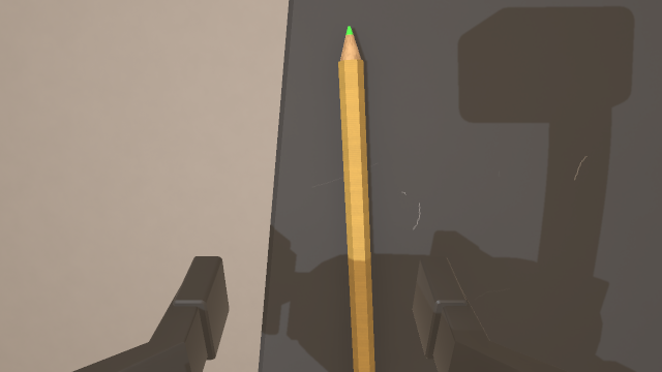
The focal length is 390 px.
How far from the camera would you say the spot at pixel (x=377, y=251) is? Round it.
14cm
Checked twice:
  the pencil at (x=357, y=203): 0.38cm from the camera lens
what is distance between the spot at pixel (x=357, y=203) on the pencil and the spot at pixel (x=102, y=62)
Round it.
112cm
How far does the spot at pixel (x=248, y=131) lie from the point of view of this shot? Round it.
102cm
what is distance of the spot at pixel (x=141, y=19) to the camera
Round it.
98cm
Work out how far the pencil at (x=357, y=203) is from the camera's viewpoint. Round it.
That 0.38cm doesn't fit this picture. I'd estimate 13cm.
